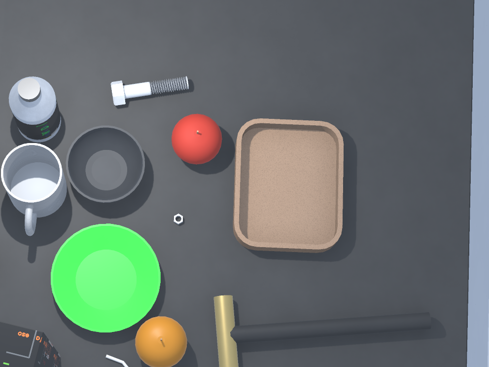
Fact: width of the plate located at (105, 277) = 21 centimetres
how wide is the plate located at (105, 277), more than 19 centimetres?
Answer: yes
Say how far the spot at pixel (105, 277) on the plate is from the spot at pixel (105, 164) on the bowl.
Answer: 23 centimetres
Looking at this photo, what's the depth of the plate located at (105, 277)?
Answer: 260 centimetres
